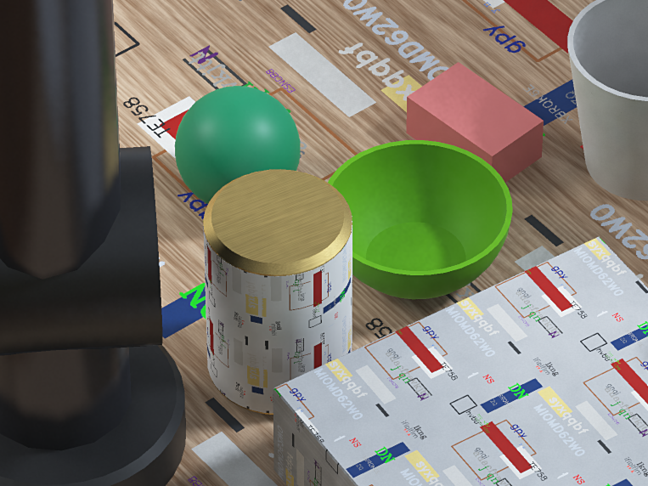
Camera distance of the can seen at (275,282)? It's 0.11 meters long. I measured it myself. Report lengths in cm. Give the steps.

Real span ≈ 11.0 cm, as given
Edges: (277, 169), (277, 386)
Span in the image = 386 − 169 = 217 px
Focal length ≈ 4100 px
Depth = focal length × real span ÷ span in the image = 4100 × 11.0 ÷ 217 = 207.8 cm
